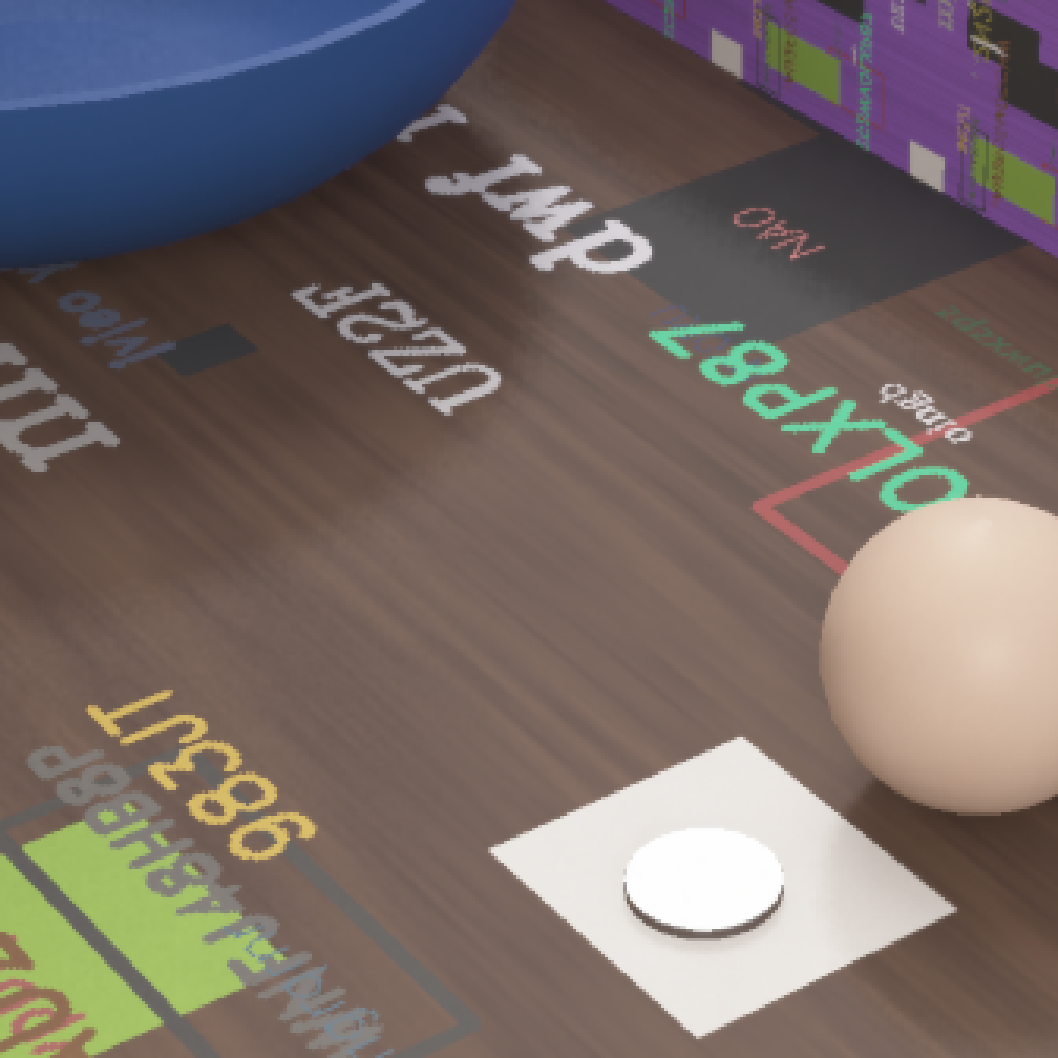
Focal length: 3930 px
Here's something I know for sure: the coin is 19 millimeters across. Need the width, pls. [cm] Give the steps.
Physical size = 1.9 cm (your figure)
There's nothing to calculate: the width is 1.9 cm.
